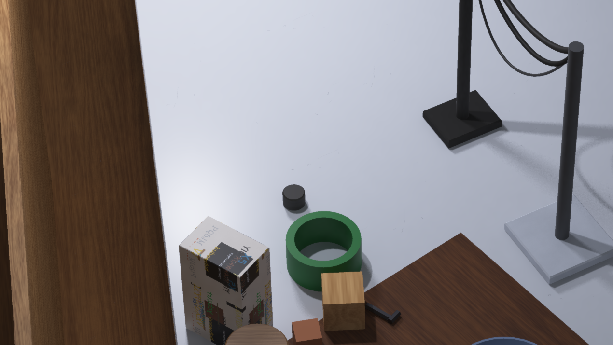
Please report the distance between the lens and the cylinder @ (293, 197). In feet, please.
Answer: 11.1 ft.
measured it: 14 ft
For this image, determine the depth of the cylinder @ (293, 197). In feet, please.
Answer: 14 ft.
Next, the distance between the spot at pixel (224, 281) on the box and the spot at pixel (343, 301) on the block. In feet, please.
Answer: 0.7 ft.
